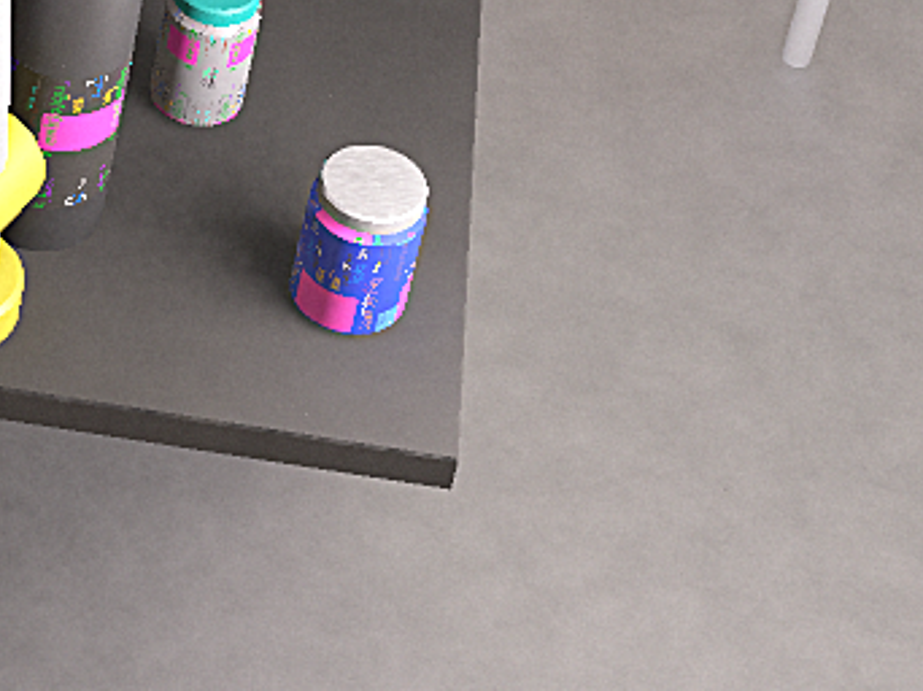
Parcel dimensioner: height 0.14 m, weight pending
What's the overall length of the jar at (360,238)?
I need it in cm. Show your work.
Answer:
Depth ≈ 322.3 cm
Edge pixels: (336, 330), (382, 150)
Apparent size = √((382 − 336)² + (330 − 150)²) = 186 px
Focal length ≈ 5000 px
True size = depth × apparent size ÷ focal length = 322.3 × 186 ÷ 5000 = 12.0 cm
